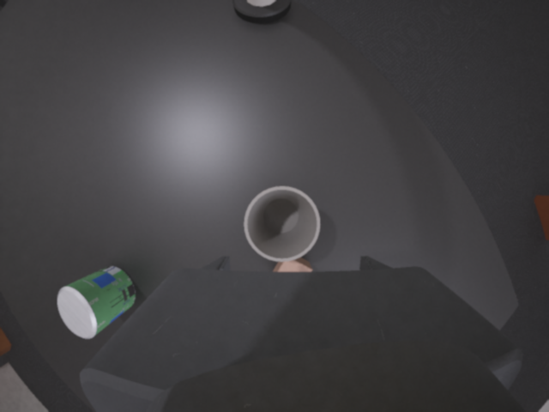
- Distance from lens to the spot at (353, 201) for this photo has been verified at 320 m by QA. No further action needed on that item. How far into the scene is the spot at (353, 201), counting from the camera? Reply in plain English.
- That 320 m doesn't fit this picture. I'd estimate 317 mm.
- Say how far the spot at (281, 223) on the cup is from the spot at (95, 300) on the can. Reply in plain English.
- I'd say 261 mm.
